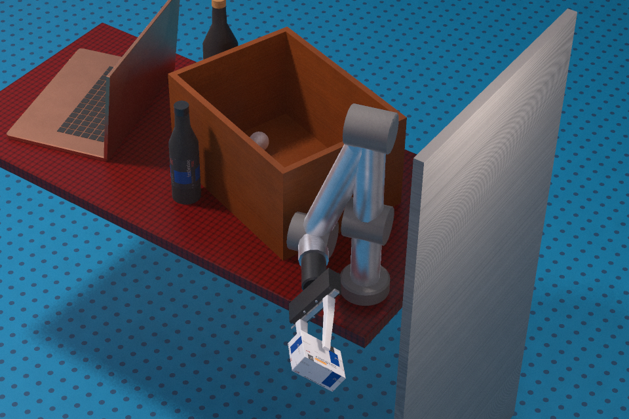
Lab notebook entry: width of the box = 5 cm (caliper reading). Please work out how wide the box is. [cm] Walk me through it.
Real size = 5.0 cm (your figure)
So the width is 5.0 cm.
